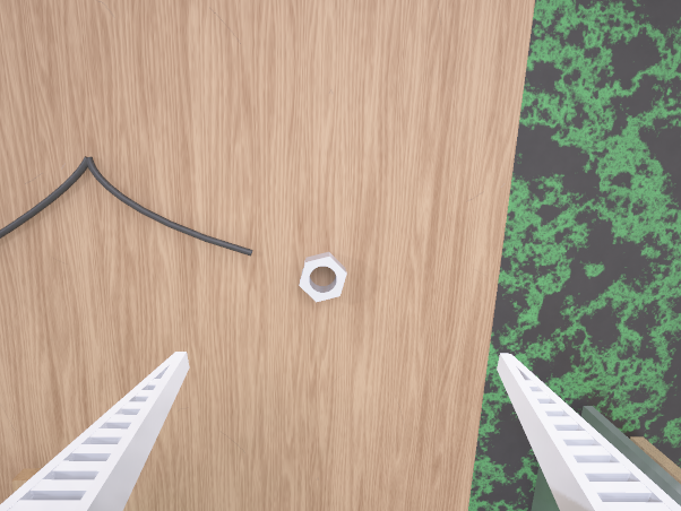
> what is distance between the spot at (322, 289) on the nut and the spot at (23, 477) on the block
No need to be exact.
It comes to 35 cm.
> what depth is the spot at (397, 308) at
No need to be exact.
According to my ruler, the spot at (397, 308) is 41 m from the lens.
41 m can't be right. It looks like about 41 cm.
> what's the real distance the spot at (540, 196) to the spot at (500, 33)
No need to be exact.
That's roughly 111 cm.
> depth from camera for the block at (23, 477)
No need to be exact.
41 cm, roughly.
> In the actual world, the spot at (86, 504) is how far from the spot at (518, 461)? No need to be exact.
Around 180 cm.
